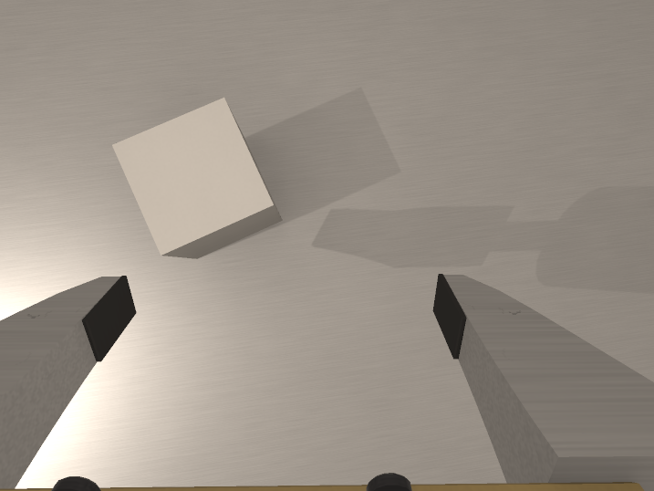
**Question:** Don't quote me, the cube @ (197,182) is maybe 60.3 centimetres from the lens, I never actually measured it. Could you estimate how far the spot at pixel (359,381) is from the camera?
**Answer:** 13.9 centimetres, roughly.

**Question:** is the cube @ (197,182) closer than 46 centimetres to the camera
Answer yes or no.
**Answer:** Yes.

